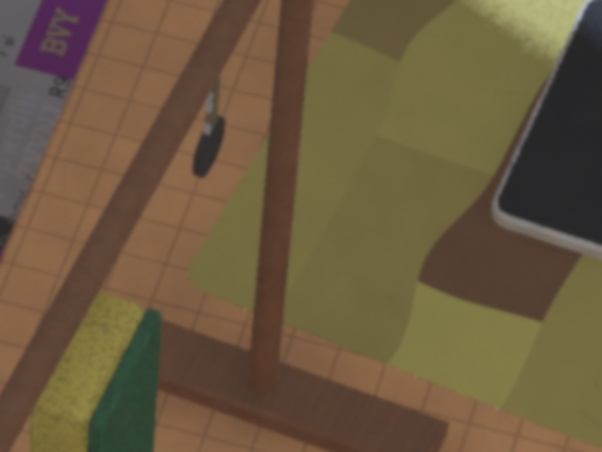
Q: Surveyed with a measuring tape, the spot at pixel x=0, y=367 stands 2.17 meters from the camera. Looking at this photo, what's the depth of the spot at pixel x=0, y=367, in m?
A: From what you told me, 2.17 meters.
